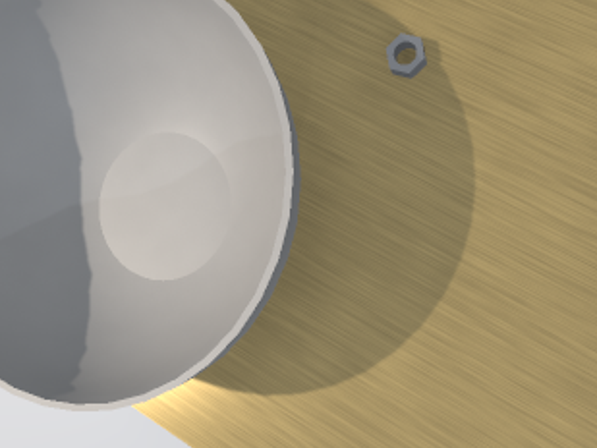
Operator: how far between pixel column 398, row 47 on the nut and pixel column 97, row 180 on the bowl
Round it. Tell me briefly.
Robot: approx 17 cm
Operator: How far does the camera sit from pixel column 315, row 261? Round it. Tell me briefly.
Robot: It's 33 cm away.
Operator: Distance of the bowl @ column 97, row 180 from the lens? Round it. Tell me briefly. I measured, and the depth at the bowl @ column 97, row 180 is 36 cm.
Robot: The depth is 36 cm.
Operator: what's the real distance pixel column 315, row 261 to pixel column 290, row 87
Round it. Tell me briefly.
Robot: I get 8 cm.
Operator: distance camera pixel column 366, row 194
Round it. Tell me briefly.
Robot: 32 cm from the camera.
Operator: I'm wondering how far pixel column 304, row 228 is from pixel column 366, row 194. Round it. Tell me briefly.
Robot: Straight line: 3 cm.
